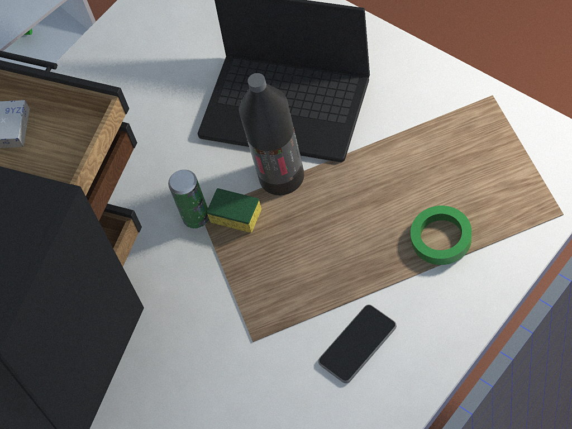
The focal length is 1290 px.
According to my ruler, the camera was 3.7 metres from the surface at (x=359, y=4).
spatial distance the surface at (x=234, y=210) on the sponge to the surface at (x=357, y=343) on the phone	0.36 metres.
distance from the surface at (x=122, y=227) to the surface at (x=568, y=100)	1.5 metres.
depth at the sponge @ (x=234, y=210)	2.5 metres.
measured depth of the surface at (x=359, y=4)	3.7 metres.
